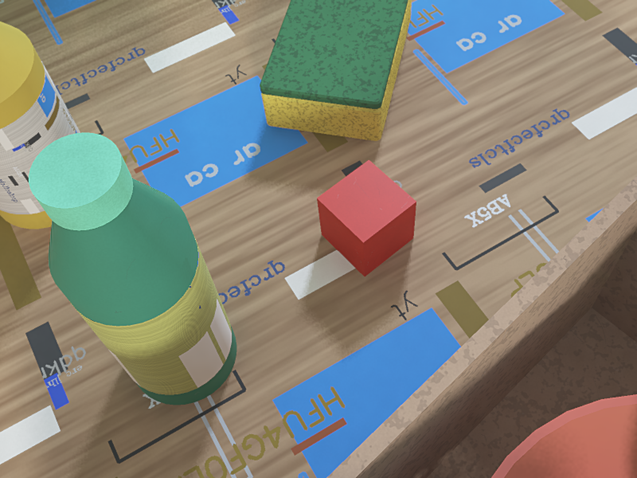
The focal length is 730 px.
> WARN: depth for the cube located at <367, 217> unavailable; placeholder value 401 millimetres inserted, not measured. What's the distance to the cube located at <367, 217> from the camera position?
About 357 millimetres.
